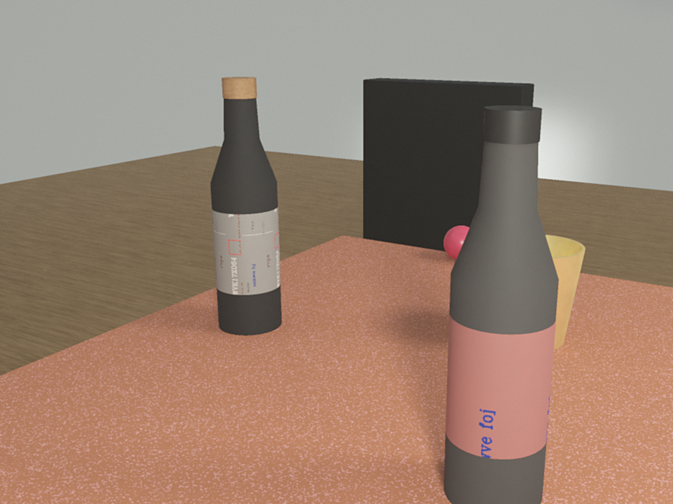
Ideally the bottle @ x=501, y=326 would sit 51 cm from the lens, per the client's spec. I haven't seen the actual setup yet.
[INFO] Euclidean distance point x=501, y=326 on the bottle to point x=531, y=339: 1.9 cm
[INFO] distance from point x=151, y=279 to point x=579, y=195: 280.2 cm
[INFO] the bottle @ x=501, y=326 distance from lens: 39.2 cm
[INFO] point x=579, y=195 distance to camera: 466.5 cm
